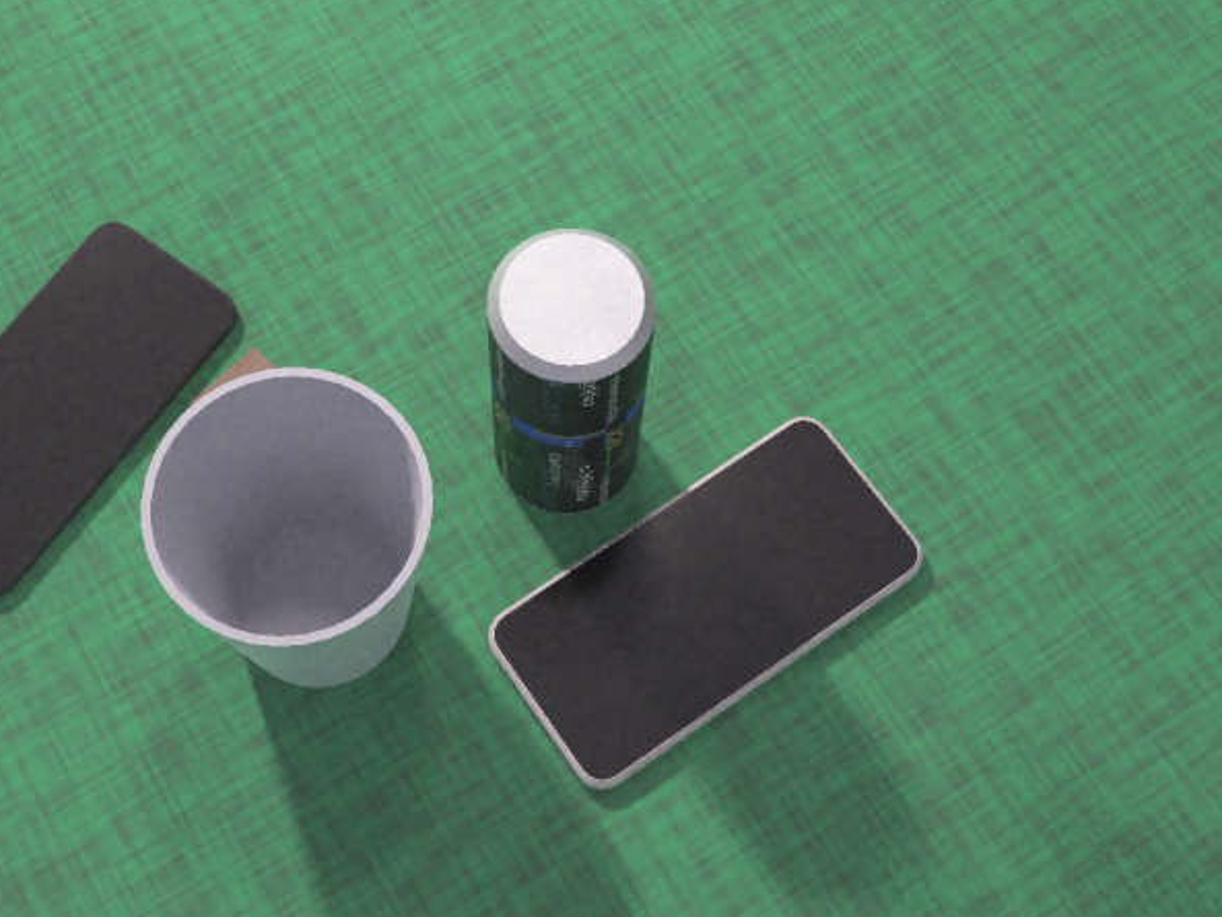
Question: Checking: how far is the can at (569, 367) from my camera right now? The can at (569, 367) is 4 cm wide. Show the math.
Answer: Physical size ≈ 4.0 cm (as stated)
Endpoints: (491, 370), (648, 370)
Size in pixels = 648 − 491 = 157 px
Focal length ≈ 1980 px
Distance = focal length × physical size ÷ size in pixels = 1980 × 4.0 ÷ 157 = 50.4 cm
